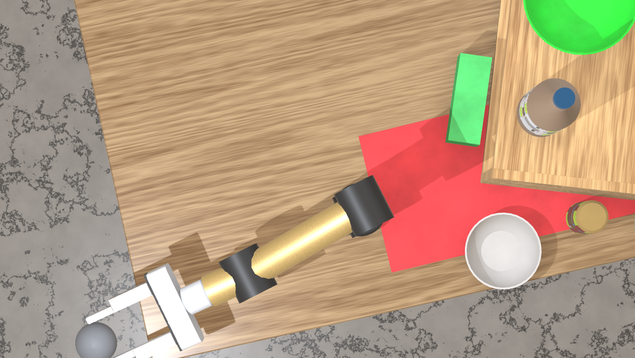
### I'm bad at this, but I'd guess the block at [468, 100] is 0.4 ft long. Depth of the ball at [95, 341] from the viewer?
10.3 ft.

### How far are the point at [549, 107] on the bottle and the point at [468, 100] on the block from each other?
1.3 ft.

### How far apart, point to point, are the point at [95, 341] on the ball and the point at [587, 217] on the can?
2.7 ft.

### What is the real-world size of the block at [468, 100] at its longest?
0.5 ft.

